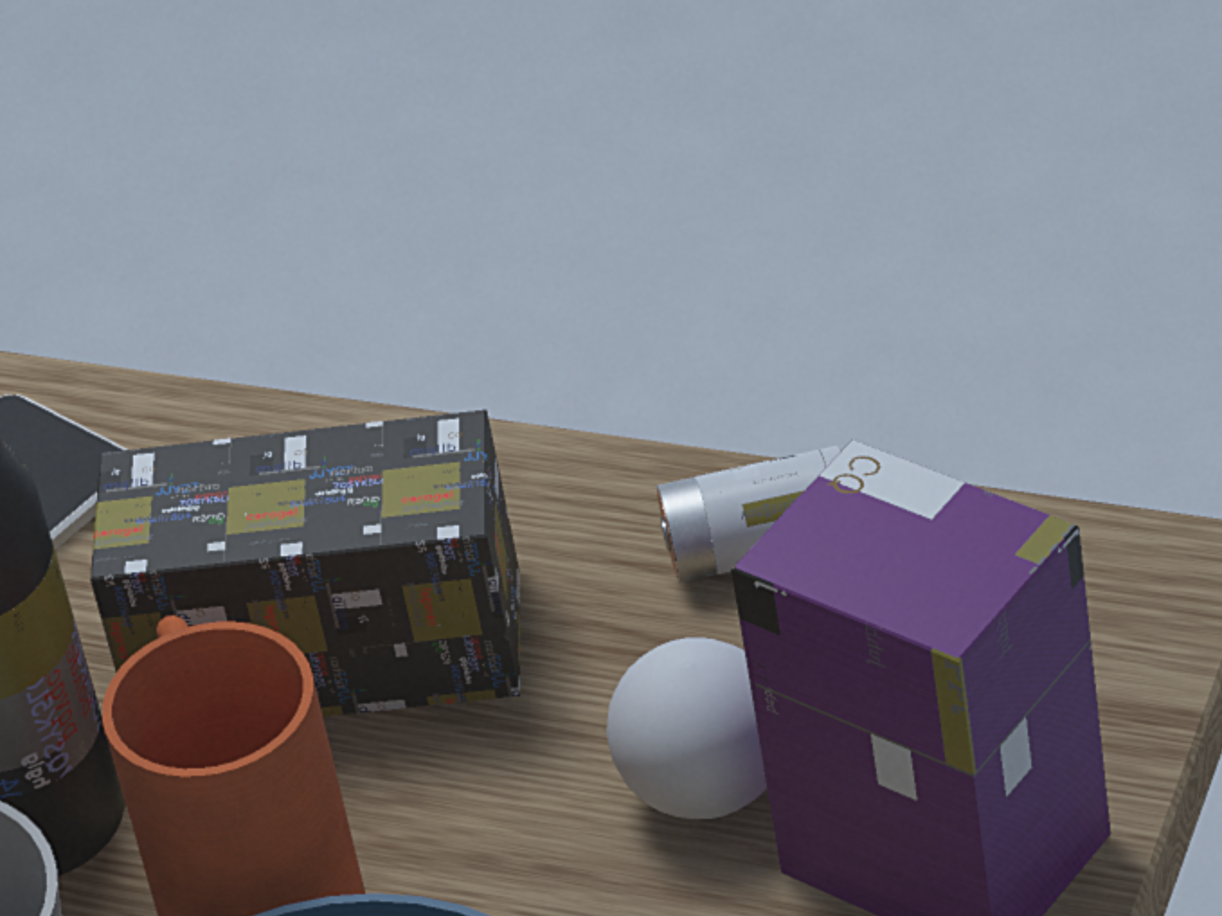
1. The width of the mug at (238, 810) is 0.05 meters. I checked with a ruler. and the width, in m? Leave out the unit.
0.05
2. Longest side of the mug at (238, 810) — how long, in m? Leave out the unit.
0.07
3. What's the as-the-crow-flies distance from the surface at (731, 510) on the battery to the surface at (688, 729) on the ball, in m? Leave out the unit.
0.09
